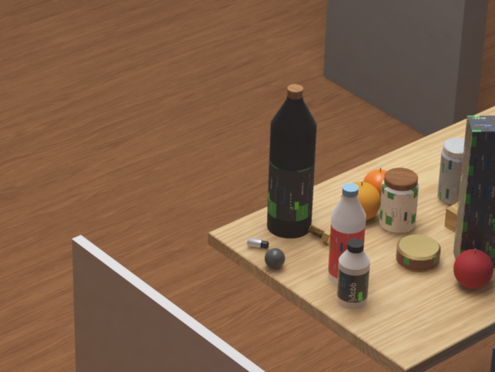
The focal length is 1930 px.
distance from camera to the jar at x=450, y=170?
3.85 meters or so.
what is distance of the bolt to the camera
Somewhere near 3.75 meters.
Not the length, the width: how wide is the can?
Just about 0.08 meters.
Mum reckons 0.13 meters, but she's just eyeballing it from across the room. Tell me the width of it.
roughly 0.08 meters
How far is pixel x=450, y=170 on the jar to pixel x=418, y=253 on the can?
Looks like 0.24 meters.
